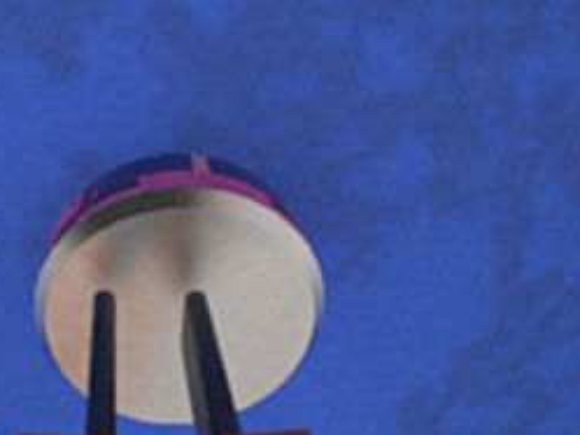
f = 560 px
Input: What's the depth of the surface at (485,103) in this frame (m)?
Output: 0.186 m.
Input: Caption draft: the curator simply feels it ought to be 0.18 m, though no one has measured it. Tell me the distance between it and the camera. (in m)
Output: 0.186 m.
